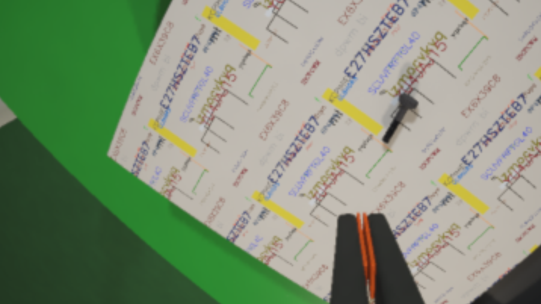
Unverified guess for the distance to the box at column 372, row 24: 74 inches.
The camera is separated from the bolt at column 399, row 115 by 7.5 inches.
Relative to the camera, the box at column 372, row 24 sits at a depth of 7.2 inches.
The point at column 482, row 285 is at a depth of 8.7 inches.
